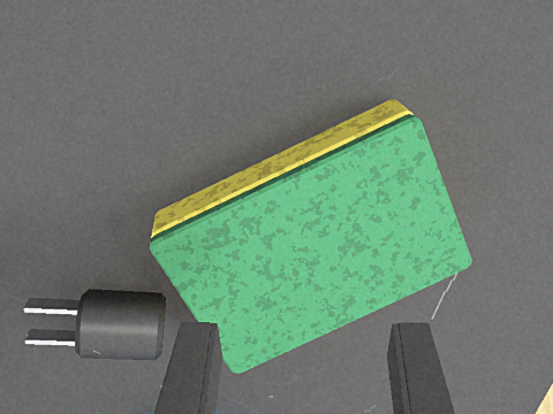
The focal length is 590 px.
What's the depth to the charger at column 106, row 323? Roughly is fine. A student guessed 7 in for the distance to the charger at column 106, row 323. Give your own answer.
8 in.

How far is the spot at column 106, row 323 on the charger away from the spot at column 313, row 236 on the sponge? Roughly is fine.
approx 3 in

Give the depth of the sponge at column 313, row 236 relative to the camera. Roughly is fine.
7 in or so.

